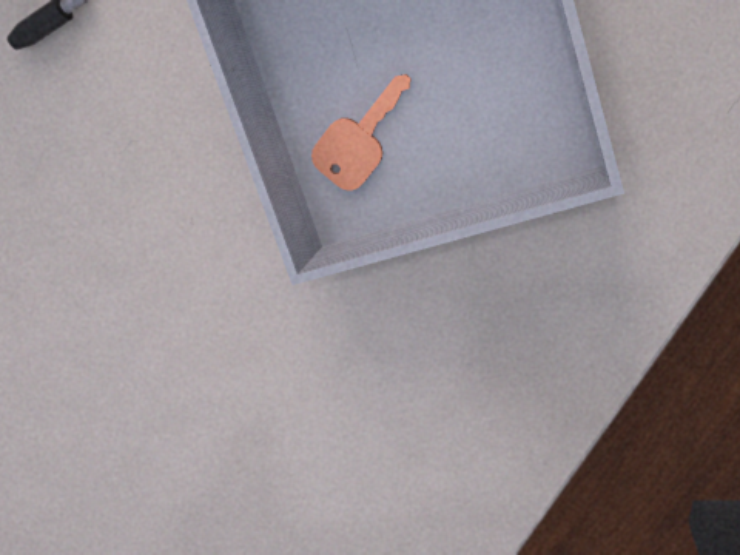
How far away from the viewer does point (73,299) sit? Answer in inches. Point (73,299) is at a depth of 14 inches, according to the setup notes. 14
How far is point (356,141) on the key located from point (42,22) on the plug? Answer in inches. 5.1
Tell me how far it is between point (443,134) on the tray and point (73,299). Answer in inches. 7
